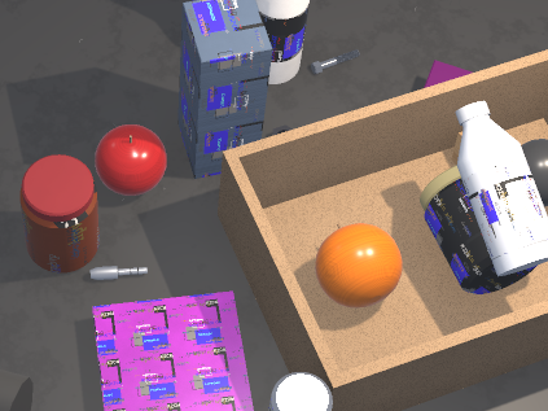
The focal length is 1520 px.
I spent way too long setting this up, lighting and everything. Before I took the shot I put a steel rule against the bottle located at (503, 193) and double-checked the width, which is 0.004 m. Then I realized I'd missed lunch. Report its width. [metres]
0.004 m can't be right. It looks like about 0.06 m.

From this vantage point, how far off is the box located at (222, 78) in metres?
1.43 m

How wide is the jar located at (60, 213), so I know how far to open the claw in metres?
0.07 m

